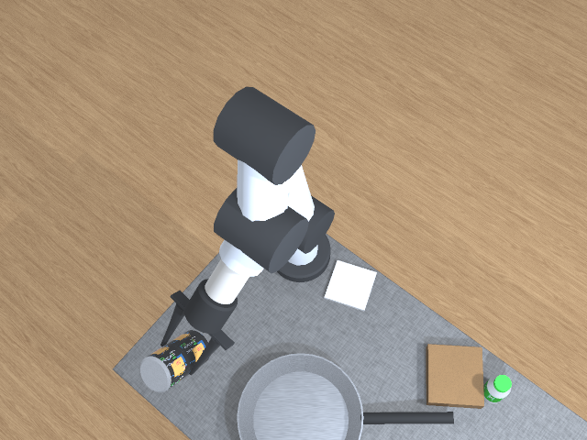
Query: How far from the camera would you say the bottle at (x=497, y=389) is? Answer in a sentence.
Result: The bottle at (x=497, y=389) has a depth from the camera of 1.271 meters.
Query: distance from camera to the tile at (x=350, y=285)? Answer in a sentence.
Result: In camera coordinates, the tile at (x=350, y=285) has a depth of 1.454 meters.
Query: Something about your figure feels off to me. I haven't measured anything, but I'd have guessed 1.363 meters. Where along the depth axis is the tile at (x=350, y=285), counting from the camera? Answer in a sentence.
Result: The range from the camera to the tile at (x=350, y=285) is 1.454 meters.
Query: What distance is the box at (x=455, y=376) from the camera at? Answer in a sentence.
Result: The depth of the box at (x=455, y=376) is 1.342 meters.
